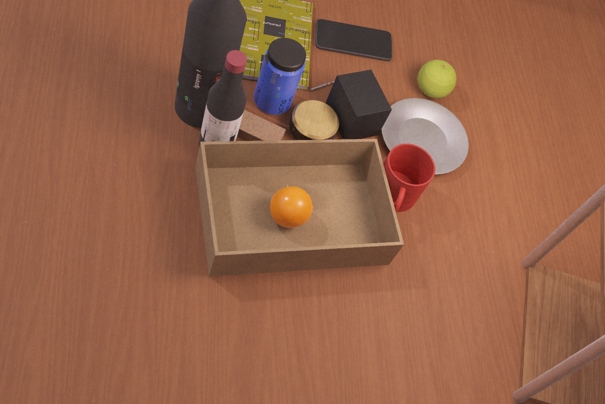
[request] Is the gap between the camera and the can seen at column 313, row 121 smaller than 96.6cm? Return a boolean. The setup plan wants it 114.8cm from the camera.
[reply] false
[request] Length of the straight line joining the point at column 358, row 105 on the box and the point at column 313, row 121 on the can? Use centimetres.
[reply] approx. 8.4cm
